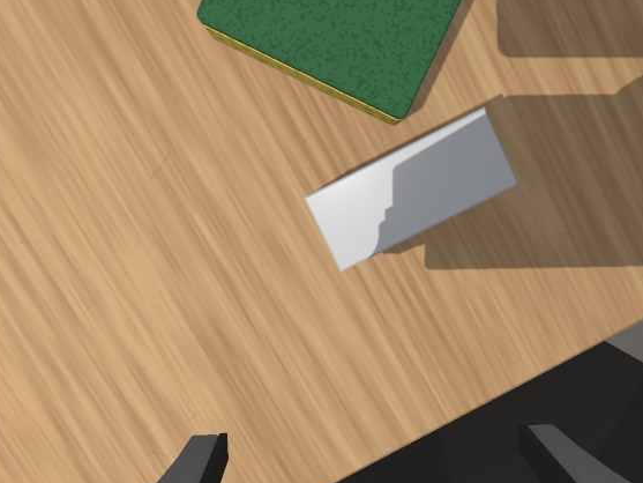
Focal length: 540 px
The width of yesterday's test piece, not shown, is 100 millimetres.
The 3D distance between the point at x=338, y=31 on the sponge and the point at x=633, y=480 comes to 613 millimetres.
